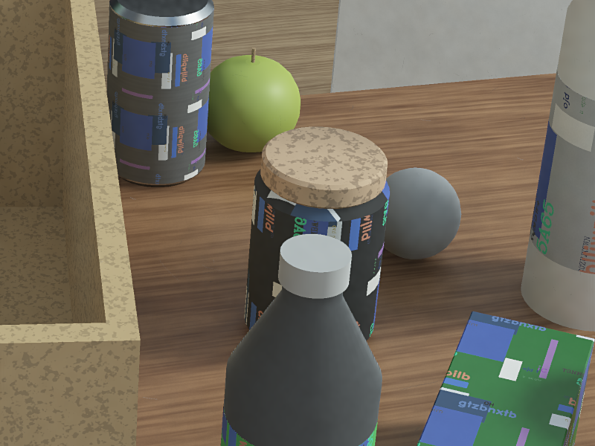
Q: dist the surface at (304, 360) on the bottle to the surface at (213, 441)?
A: approx 23 cm
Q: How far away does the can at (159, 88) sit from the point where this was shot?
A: That's 118 cm.
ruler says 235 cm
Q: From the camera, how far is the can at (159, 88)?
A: The camera is 235 cm from the can at (159, 88).
